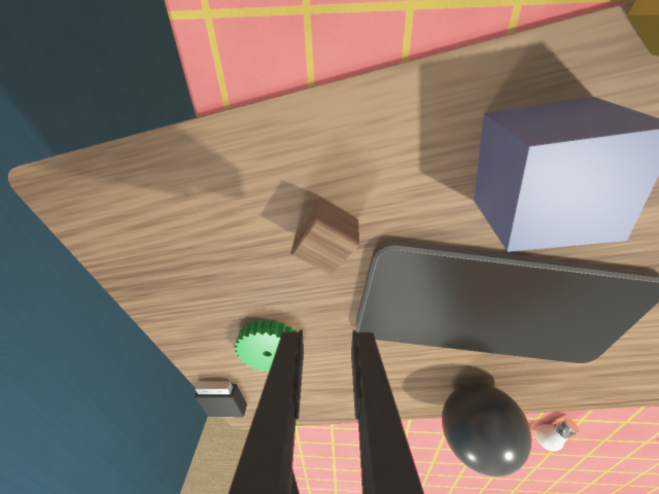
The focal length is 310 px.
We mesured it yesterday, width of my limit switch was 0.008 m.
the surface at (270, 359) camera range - 0.214 m.
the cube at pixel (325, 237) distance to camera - 0.136 m.
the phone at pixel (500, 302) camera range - 0.173 m.
